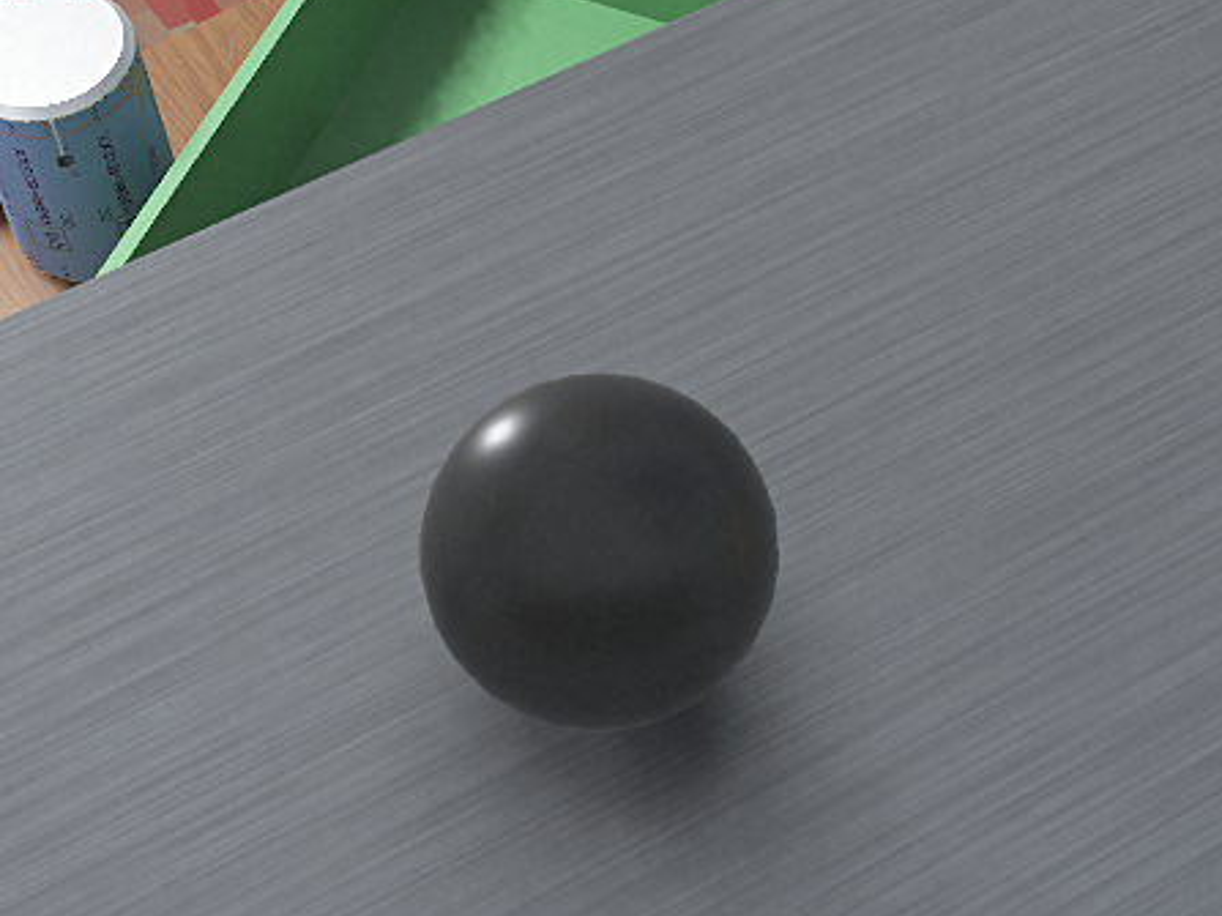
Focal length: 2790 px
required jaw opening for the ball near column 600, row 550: 2.2 inches
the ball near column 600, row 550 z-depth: 16.3 inches
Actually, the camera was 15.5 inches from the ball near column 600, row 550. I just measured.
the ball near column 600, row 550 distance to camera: 15.5 inches
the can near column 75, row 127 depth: 41.7 inches
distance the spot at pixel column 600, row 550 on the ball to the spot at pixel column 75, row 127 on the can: 28.9 inches
